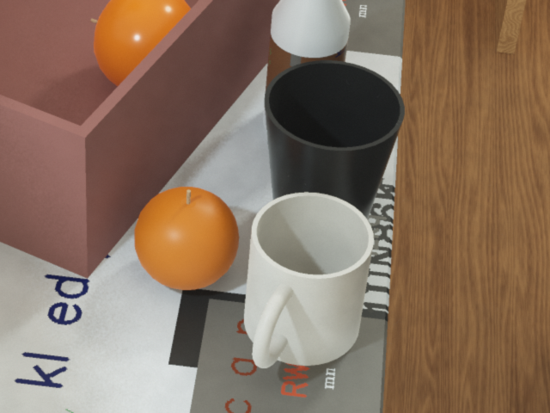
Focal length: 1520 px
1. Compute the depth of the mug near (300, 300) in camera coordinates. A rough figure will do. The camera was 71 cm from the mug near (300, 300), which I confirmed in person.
71 cm.
